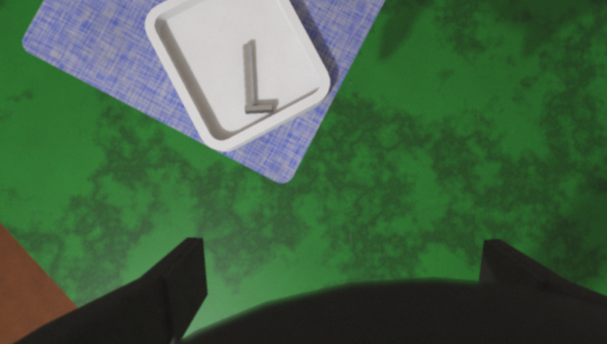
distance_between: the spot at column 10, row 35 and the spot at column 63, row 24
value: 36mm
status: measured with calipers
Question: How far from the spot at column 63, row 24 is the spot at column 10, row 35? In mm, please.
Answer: 36

